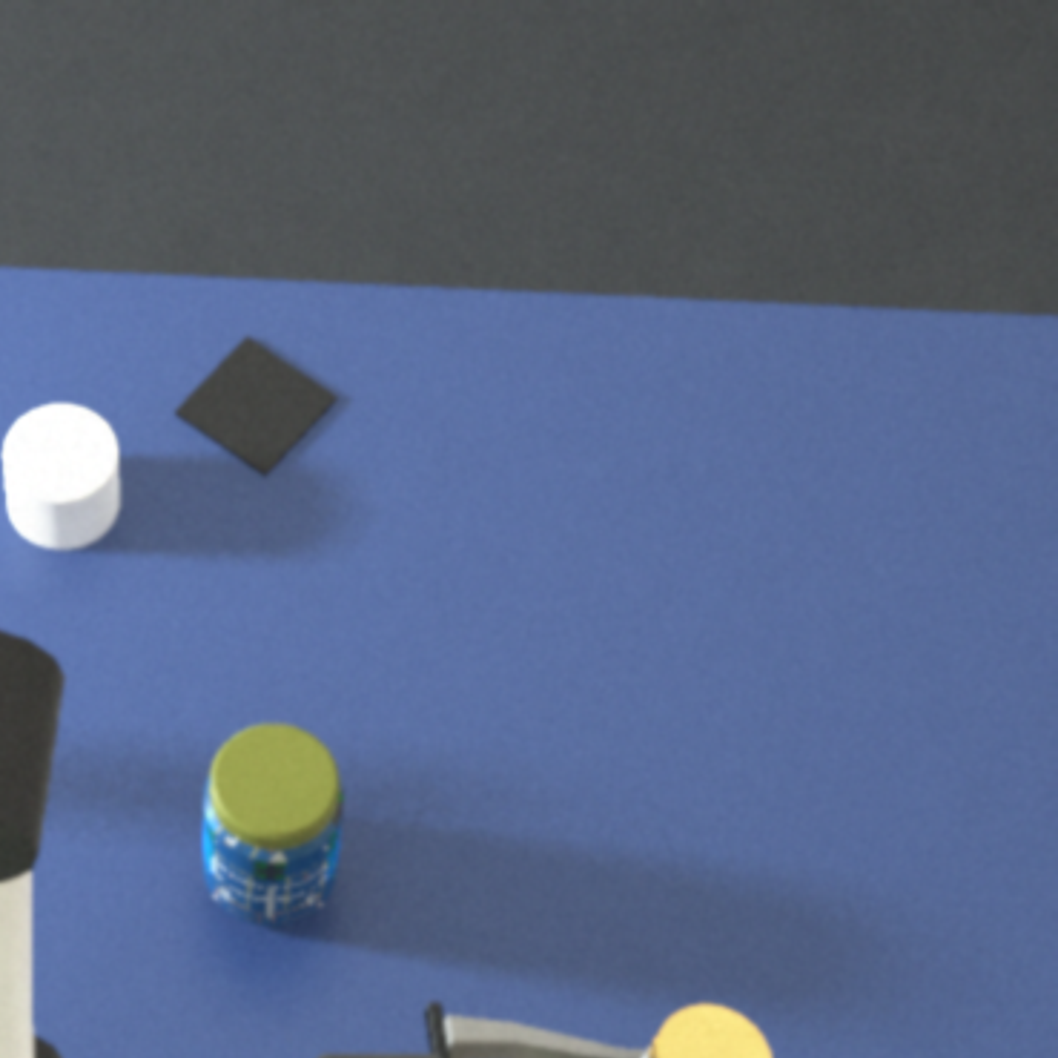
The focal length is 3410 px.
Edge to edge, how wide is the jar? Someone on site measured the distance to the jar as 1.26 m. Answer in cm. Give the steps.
Distance = 126.0 cm (as stated)
Edges: (205, 824), (339, 824)
Span in pixels = 339 - 205 = 134 px
Actual span = distance · span in pixels / focal length = 126.0 · 134 / 3410 = 5.0 cm
